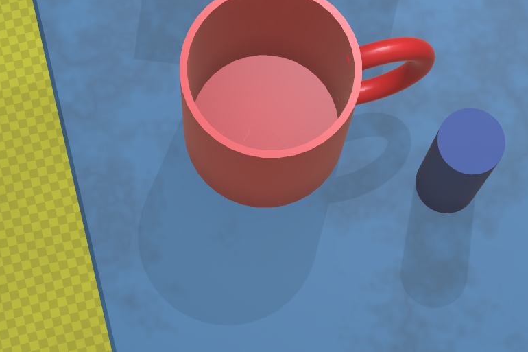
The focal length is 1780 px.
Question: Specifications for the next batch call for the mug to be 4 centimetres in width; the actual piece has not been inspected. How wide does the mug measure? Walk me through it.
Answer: Distance from the camera ≈ 71.8 cm
Opposite edges: (206, 7), (344, 139)
Size in pixels = √((344 − 206)² + (139 − 7)²) = 191 px
Physical size = distance from the camera × size in pixels / focal length = 71.8 × 191 / 1780 = 7.7 cm
